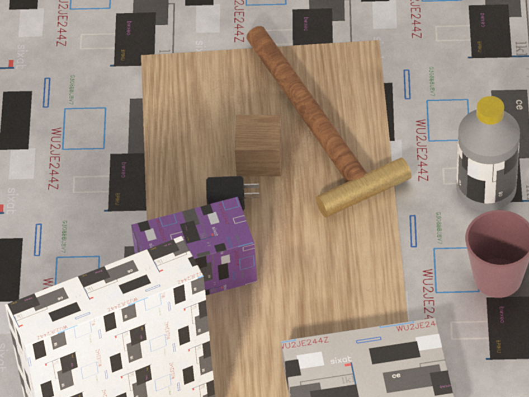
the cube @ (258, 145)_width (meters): 0.05
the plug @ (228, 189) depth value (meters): 3.02
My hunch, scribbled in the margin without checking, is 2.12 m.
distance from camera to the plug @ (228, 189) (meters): 3.02
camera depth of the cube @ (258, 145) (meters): 3.03
